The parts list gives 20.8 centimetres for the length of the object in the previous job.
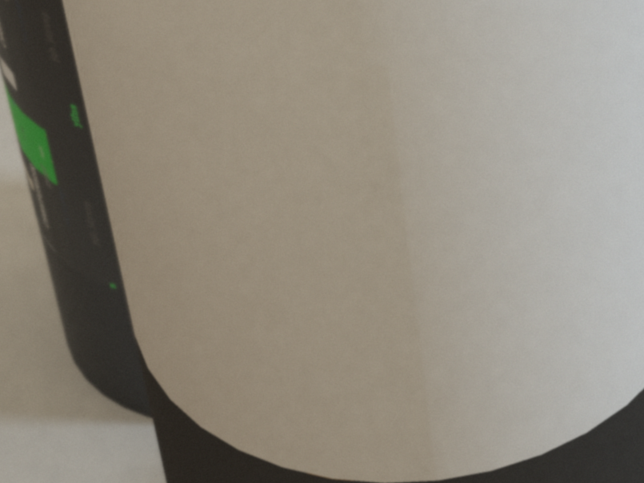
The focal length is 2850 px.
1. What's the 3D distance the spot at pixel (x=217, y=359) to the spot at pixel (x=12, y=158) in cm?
31.1
